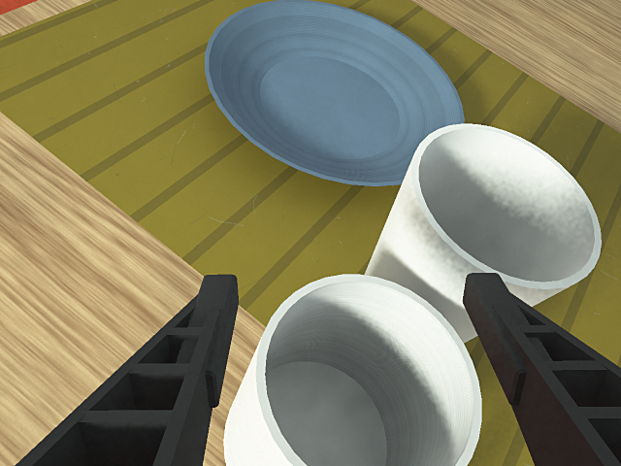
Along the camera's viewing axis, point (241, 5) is 42.4 centimeters out.
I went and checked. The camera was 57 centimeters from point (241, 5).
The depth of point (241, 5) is 57 centimeters.
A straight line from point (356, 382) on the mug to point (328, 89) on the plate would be 29.3 centimeters long.
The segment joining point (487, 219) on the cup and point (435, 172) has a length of 5.7 centimeters.
